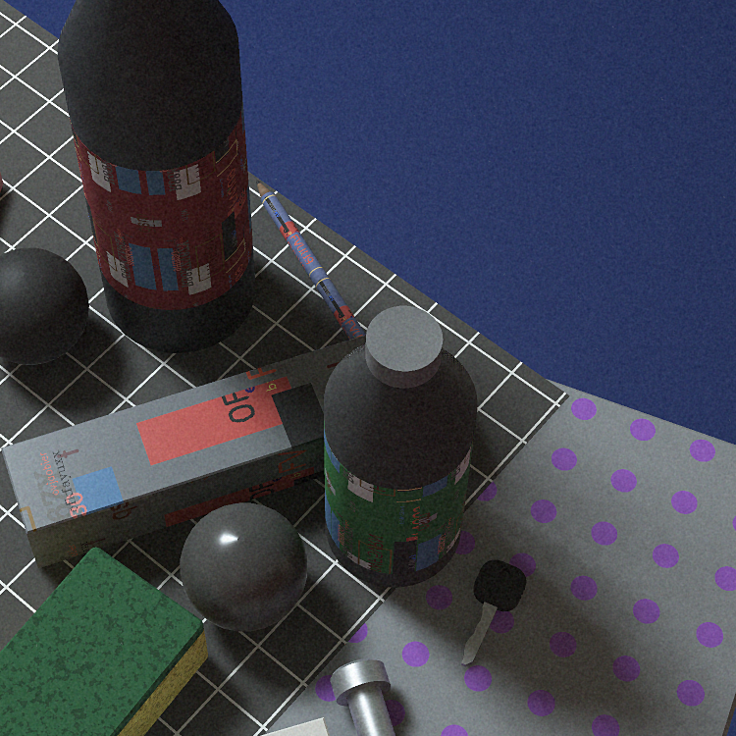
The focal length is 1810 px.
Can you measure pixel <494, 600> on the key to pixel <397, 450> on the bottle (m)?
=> 0.13
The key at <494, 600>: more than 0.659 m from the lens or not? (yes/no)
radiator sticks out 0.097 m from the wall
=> yes
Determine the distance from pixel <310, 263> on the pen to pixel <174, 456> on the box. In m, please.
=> 0.143
